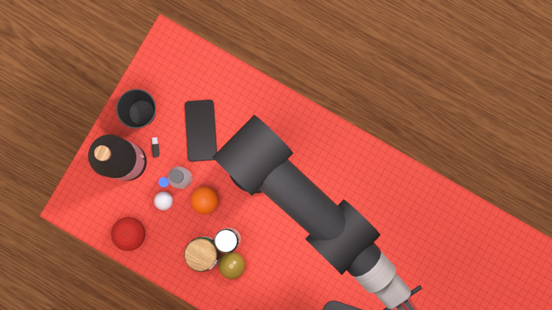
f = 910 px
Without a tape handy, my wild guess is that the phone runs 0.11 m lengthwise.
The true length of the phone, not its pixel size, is 0.14 m.
